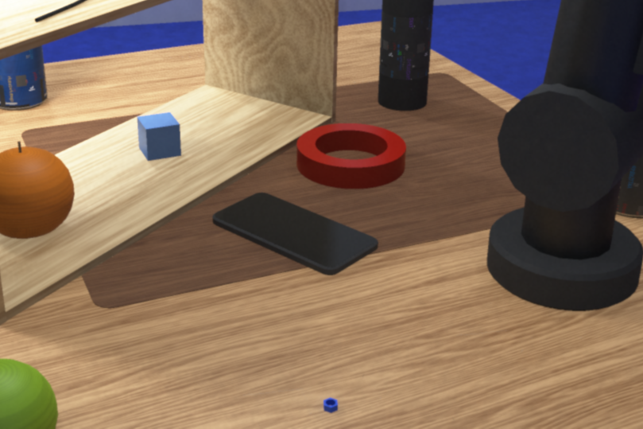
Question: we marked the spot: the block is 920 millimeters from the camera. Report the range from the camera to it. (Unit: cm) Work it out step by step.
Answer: Distance ≈ 92.0 cm (as stated)
So the depth is 92.0 cm.
